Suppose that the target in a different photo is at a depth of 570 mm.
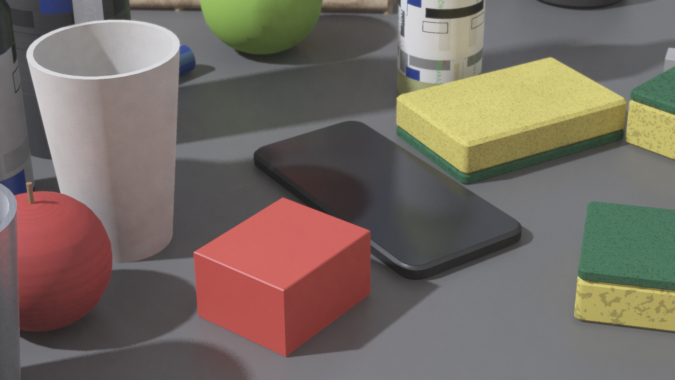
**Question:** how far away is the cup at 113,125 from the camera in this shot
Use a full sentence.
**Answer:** The range from the camera to the cup at 113,125 is 618 mm.

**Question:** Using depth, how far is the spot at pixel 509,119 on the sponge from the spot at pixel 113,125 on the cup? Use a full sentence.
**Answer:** Between the spot at pixel 509,119 on the sponge and the spot at pixel 113,125 on the cup, the distance is 239 mm.

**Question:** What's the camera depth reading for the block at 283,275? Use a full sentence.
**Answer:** The block at 283,275 has a depth from the camera of 586 mm.

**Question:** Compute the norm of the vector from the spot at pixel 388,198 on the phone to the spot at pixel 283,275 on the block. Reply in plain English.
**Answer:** Straight-line distance, the spot at pixel 388,198 on the phone to the spot at pixel 283,275 on the block: 132 mm.

